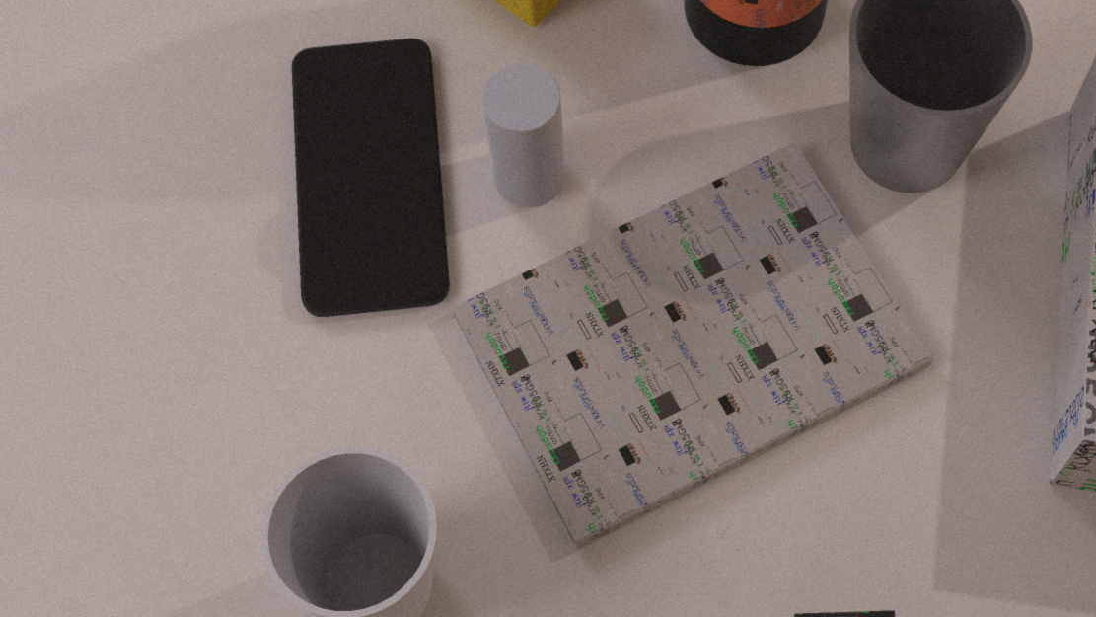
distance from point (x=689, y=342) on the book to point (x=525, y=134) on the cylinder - 13 cm
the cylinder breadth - 3.6 cm
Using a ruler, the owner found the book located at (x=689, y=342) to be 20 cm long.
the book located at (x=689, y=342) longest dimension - 20 cm
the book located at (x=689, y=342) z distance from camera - 89.9 cm
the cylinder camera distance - 86.6 cm
